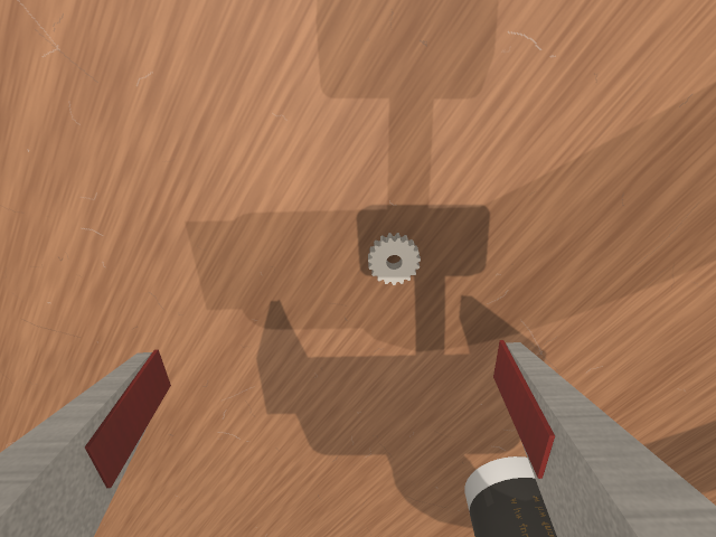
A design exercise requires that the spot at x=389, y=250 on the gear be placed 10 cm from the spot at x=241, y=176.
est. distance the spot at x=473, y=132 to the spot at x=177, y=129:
13 cm
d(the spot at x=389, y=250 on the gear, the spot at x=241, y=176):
8 cm
